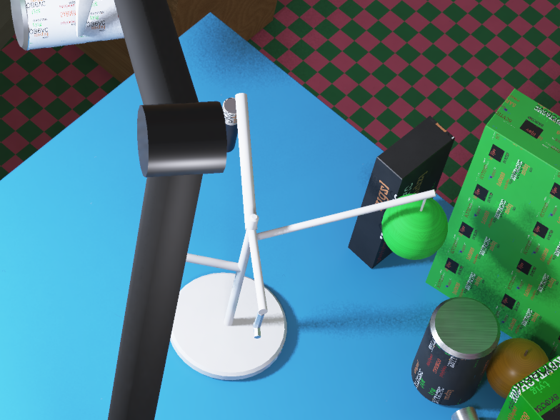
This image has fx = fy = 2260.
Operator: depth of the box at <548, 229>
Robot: 2.27 m
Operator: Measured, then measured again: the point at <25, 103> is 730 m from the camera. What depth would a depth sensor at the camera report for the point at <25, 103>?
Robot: That 730 m doesn't fit this picture. I'd estimate 3.4 m.
